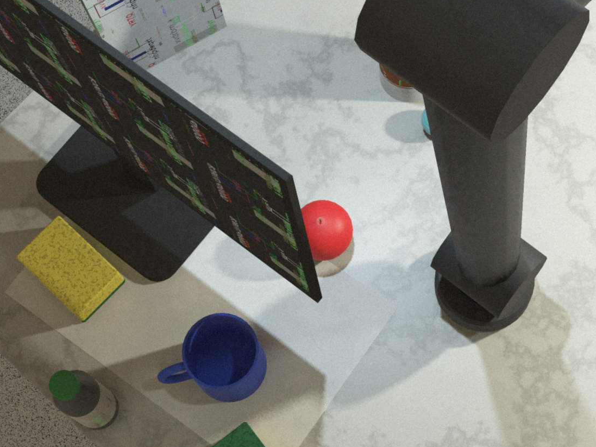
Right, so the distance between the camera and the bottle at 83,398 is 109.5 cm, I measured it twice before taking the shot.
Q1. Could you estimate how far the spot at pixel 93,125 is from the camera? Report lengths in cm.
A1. That's 112.7 cm.

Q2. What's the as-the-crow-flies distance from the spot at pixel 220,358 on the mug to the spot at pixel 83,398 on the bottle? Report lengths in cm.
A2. Straight line: 16.3 cm.

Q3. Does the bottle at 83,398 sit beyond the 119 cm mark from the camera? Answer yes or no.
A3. no

